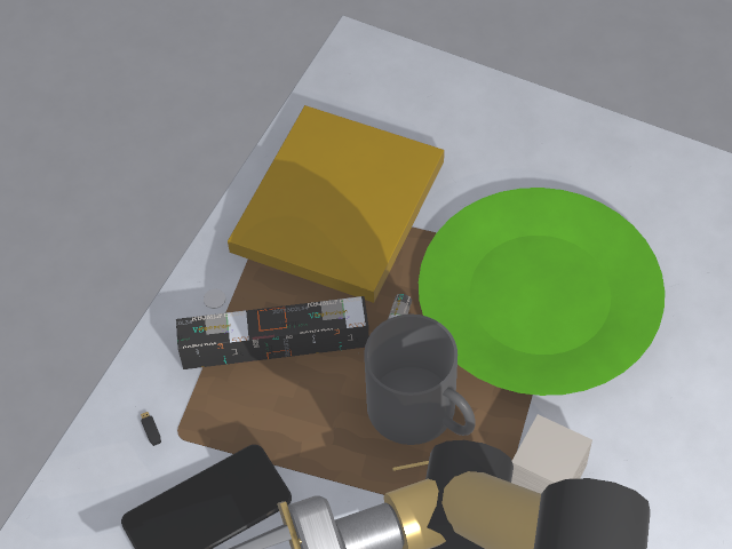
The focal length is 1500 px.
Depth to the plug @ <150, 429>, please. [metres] Looks like 1.54 metres.
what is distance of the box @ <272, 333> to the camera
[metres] Roughly 1.56 metres from the viewpoint.
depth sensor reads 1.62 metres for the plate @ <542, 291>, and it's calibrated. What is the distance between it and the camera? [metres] 1.62 metres, going by the figure you gave.
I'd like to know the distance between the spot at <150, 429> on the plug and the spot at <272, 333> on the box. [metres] 0.16 metres
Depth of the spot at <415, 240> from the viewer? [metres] That's 1.66 metres.
